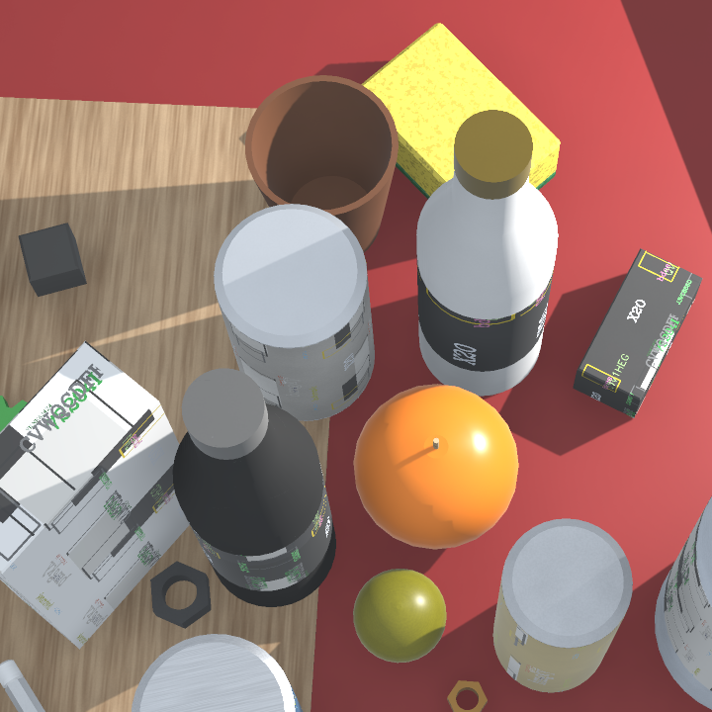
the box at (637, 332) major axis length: 0.074 metres
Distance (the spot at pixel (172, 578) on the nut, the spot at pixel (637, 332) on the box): 0.247 metres
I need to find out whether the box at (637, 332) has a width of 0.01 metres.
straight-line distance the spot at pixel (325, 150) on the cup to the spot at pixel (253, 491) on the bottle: 0.252 metres
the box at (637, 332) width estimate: 0.034 metres
